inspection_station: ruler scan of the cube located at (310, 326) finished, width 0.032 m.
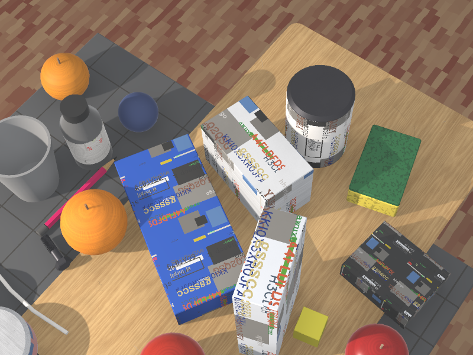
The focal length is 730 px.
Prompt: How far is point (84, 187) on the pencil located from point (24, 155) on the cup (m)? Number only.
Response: 0.097

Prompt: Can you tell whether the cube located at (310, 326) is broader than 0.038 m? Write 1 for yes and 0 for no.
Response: 0

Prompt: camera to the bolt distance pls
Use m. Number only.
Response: 0.951

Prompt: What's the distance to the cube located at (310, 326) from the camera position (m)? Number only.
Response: 0.876

